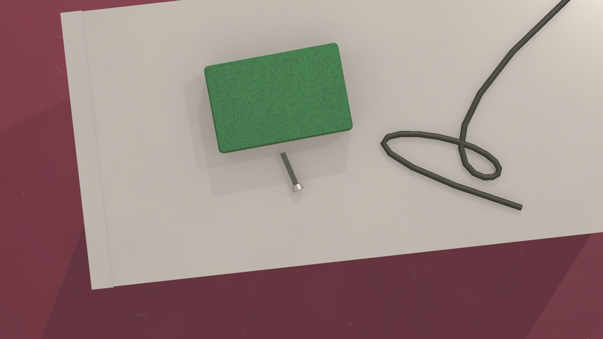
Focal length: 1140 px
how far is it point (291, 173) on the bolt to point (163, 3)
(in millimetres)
149
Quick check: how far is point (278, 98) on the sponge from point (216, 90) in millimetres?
42
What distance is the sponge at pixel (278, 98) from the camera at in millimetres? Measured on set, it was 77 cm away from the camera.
770
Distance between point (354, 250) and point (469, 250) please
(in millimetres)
446
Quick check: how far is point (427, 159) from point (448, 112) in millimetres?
36
